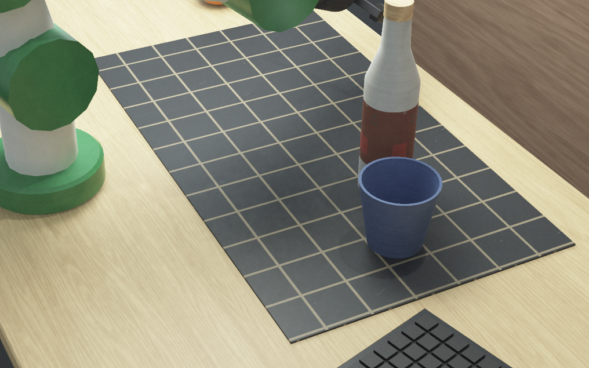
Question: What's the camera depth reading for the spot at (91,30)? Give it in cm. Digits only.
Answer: 152.7

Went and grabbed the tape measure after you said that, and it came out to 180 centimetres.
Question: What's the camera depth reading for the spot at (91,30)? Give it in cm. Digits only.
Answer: 180

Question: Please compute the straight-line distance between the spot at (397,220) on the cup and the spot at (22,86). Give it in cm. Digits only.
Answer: 47.1

